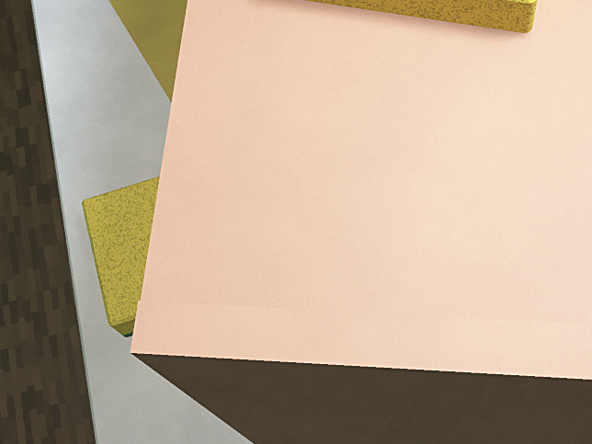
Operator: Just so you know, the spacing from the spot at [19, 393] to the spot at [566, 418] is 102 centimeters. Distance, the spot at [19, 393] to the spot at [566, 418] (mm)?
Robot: 1020
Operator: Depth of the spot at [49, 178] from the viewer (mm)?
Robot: 1329
